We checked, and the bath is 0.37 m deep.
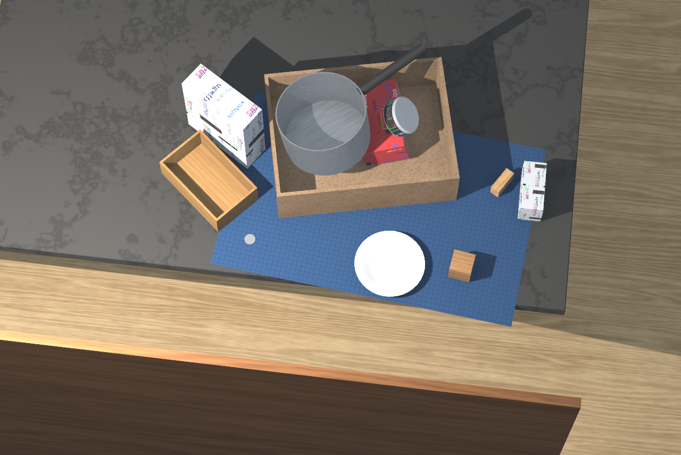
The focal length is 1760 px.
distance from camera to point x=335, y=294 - 4.55 m.
